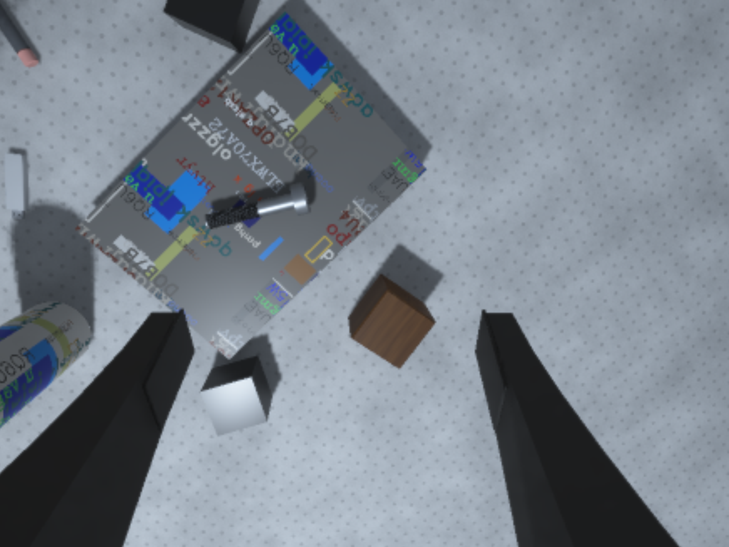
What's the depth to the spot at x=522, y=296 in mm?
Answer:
430 millimeters
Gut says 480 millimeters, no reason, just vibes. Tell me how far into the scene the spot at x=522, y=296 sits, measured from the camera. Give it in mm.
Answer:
430 millimeters
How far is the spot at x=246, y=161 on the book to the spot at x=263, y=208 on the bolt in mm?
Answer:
38 millimeters
